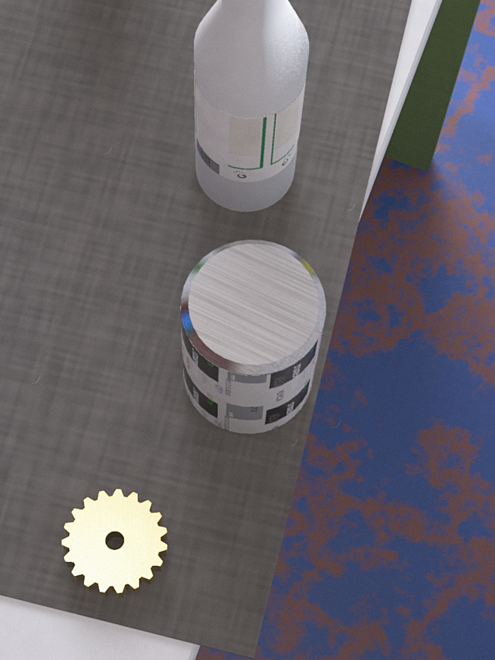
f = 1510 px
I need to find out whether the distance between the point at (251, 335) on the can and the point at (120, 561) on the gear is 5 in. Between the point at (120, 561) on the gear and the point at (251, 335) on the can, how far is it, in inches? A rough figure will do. 6 in
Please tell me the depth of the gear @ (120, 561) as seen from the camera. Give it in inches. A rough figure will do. 32 in
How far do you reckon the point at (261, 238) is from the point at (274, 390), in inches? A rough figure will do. 6 in
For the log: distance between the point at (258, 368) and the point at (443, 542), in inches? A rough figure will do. 38 in
